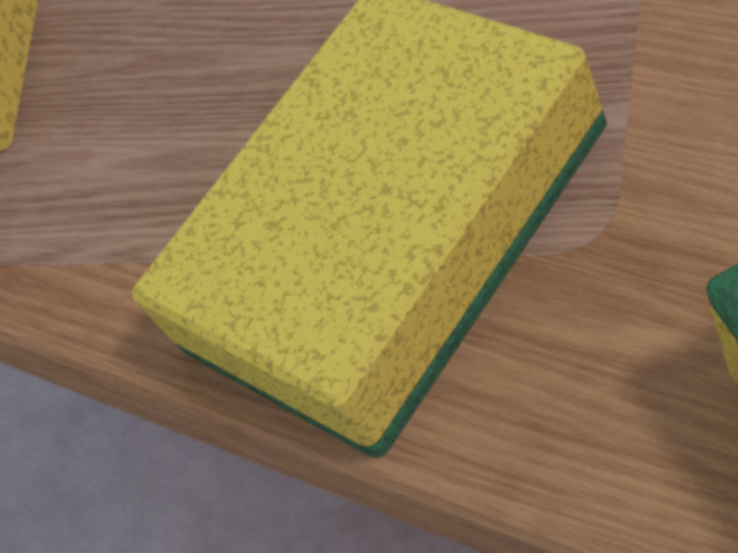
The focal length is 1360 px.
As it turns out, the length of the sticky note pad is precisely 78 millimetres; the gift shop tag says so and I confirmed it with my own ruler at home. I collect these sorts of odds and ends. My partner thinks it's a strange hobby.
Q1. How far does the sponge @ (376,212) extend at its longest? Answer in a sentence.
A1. It's about 114 millimetres long.

